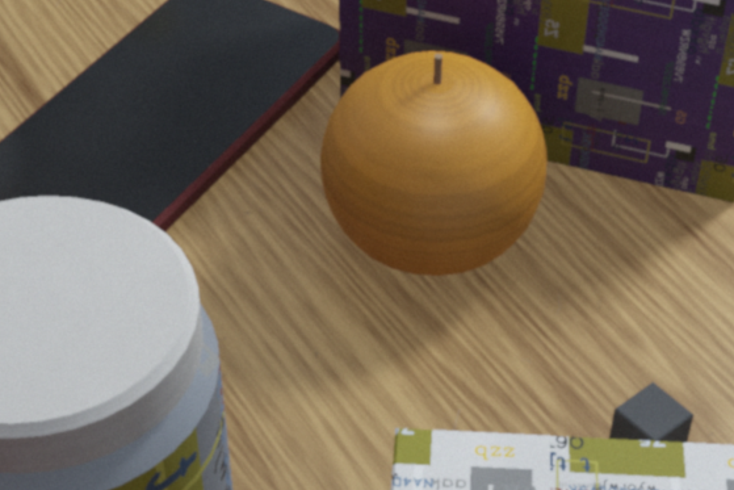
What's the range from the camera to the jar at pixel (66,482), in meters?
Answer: Along the camera's viewing axis, the jar at pixel (66,482) is 0.324 meters out.
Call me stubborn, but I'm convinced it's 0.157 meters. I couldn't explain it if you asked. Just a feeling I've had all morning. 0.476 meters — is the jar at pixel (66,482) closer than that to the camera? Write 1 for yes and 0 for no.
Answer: 1
